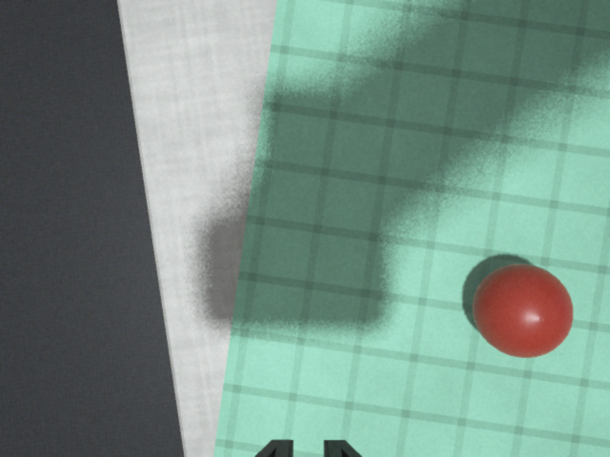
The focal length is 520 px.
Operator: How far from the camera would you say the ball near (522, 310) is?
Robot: The camera sees the ball near (522, 310) at a depth of 21.9 cm.
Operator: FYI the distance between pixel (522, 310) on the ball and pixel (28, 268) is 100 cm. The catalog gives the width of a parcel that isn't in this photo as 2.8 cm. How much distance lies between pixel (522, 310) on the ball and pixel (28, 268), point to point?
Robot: Taking depth into account, pixel (522, 310) on the ball and pixel (28, 268) are 100 cm apart.
